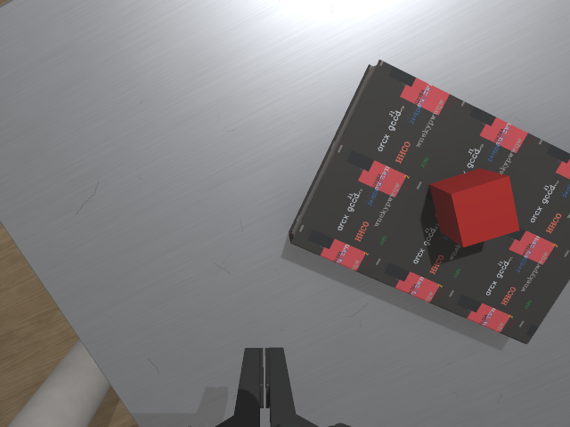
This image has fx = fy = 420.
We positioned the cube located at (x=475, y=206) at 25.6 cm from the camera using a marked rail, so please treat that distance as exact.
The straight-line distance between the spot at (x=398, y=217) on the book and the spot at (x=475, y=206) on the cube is 5.1 cm.
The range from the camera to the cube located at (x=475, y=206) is 25.6 cm.
